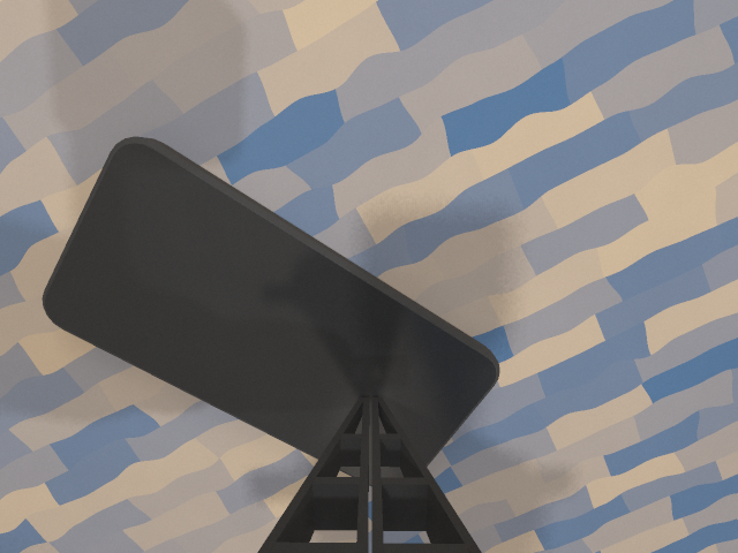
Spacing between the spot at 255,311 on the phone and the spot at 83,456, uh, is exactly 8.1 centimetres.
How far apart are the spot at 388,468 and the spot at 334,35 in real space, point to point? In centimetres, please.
12.6
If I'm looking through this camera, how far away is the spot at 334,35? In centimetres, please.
9.8
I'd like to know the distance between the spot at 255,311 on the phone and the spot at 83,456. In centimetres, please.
8.1
